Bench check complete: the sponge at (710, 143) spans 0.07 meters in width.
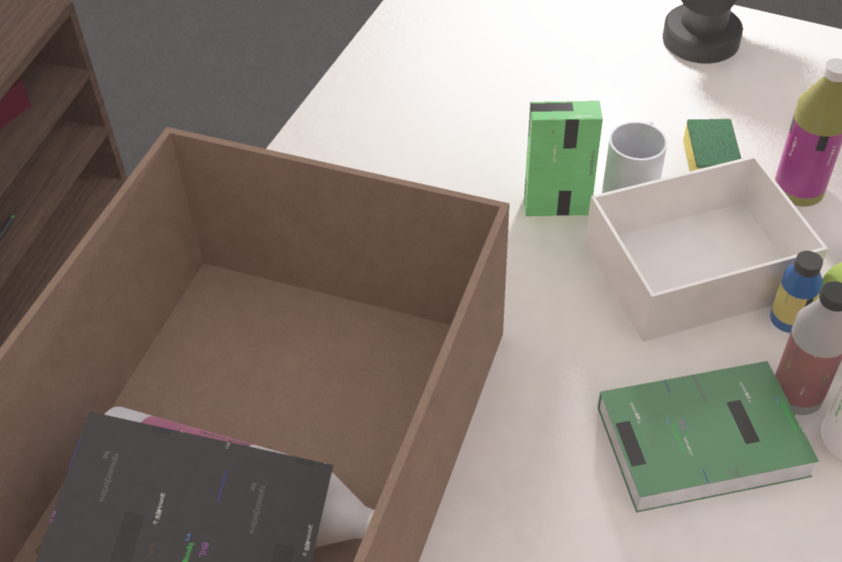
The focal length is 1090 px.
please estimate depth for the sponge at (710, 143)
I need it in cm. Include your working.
Real span = 7.0 cm (from the question)
Endpoints: (684, 146), (734, 134)
Span in the image = sqrt((734 - 684)^2 + (146 - 134)^2) = 51 px
Depth = focal length * real span / span in the image = 1090 * 7.0 / 51 = 149.6 cm
